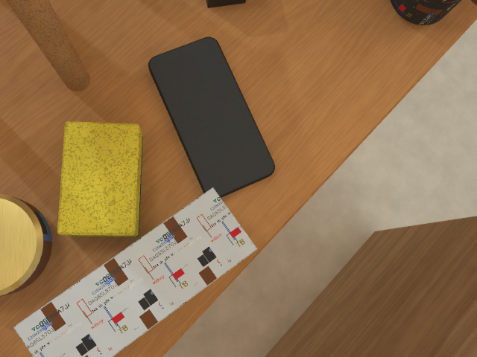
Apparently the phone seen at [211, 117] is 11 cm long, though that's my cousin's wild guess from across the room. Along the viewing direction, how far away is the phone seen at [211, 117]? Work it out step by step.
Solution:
Physical size ≈ 14.9 cm
Opposite edges: (180, 46), (243, 188)
Apparent size = √((243 − 180)² + (188 − 46)²) = 155 px
Focal length ≈ 480 px
Depth = focal length × physical size ÷ apparent size = 480 × 14.9 ÷ 155 = 46.1 cm
